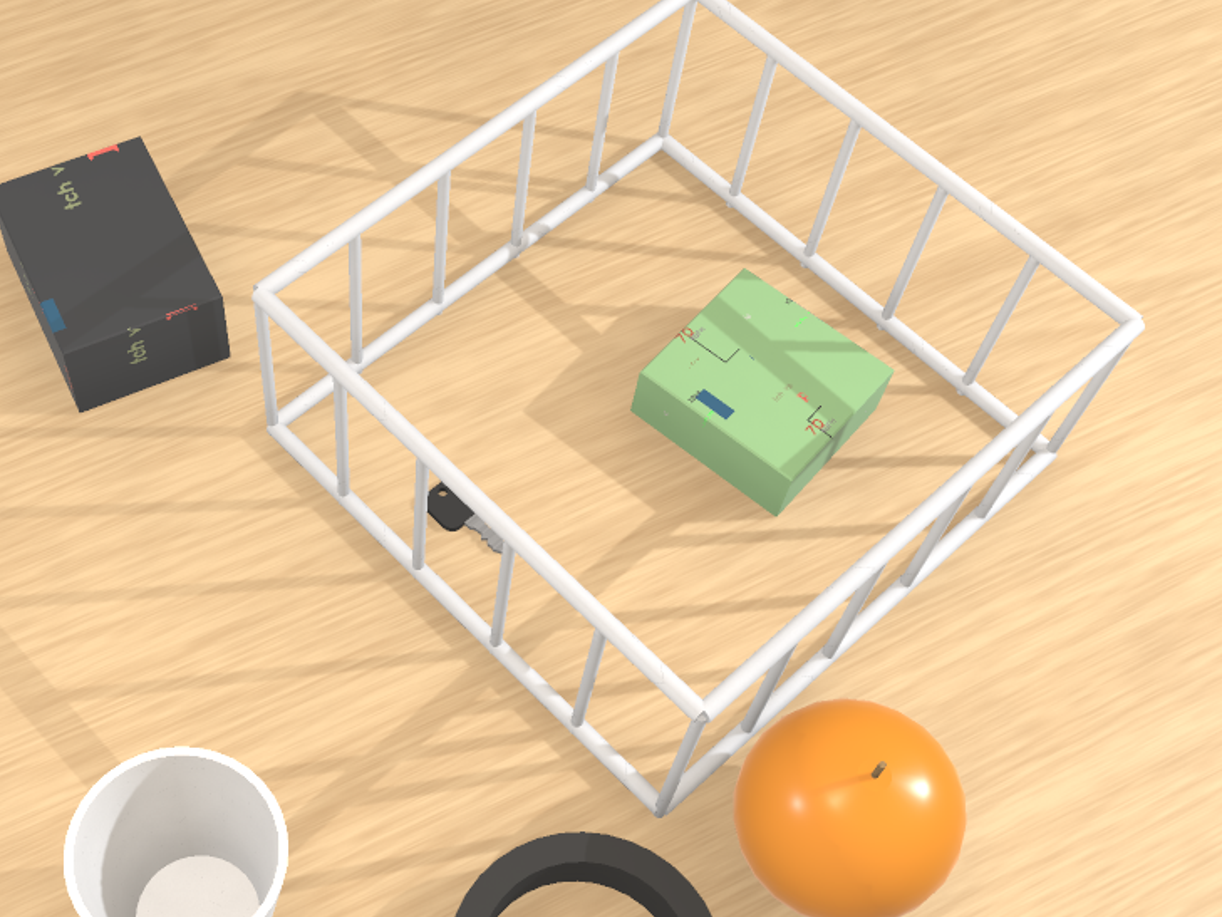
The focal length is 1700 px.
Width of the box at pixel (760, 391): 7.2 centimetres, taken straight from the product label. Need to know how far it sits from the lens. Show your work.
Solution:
True size = 7.2 cm (as stated)
Edge pixels: (680, 331), (839, 446)
Size in the image = √((839 - 680)² + (446 - 331)²) = 196 px
Depth = focal length × true size / size in the image = 1700 × 7.2 / 196 = 62.4 cm
